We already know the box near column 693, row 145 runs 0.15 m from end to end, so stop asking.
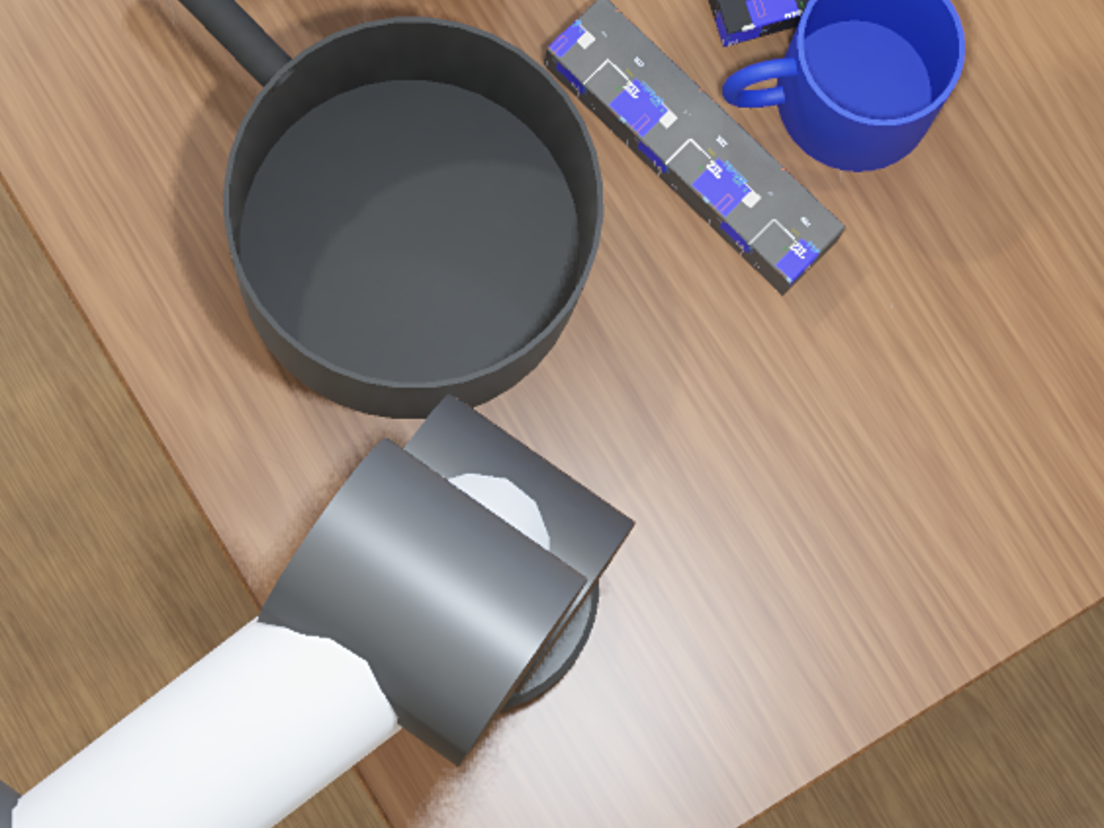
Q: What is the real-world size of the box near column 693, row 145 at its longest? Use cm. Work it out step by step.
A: Physical span ≈ 15.0 cm (as stated)
There's nothing to calculate: the length is 15.0 cm.
